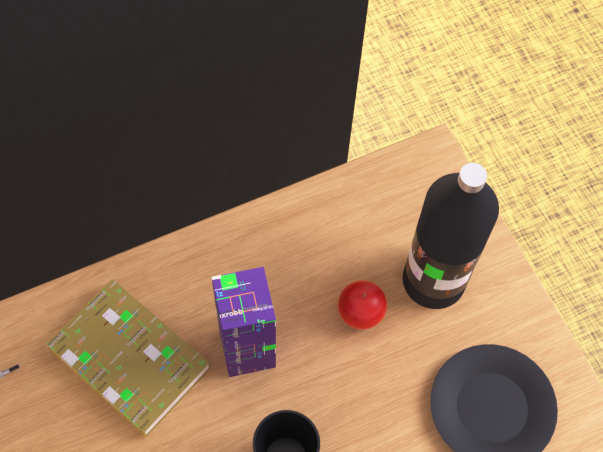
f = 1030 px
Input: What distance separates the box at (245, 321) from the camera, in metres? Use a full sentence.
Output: The camera sees the box at (245, 321) at a depth of 1.2 metres.
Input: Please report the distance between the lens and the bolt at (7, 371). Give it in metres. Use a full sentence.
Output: In camera coordinates, the bolt at (7, 371) has a depth of 1.35 metres.
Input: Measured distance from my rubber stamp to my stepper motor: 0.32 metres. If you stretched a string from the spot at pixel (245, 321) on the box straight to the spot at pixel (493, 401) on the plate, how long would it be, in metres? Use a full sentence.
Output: A straight line from the spot at pixel (245, 321) on the box to the spot at pixel (493, 401) on the plate would be 0.37 metres long.
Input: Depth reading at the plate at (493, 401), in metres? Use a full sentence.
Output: The z-distance from the camera to the plate at (493, 401) is 1.36 metres.
